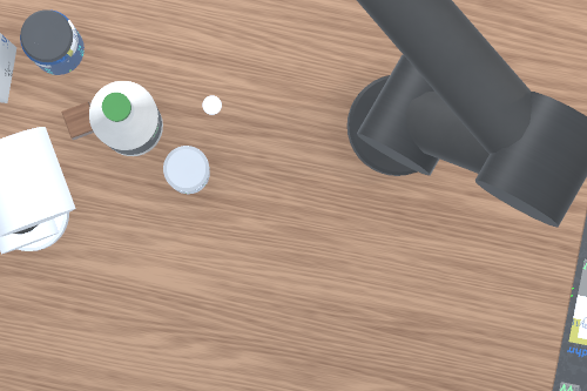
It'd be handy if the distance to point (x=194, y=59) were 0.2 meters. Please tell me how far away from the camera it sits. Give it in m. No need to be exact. ~1.9 meters.
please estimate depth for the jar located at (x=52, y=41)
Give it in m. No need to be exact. ~1.7 meters.
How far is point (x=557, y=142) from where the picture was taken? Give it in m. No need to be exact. ~1.5 meters.
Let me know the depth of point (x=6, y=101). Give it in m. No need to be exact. ~1.9 meters.
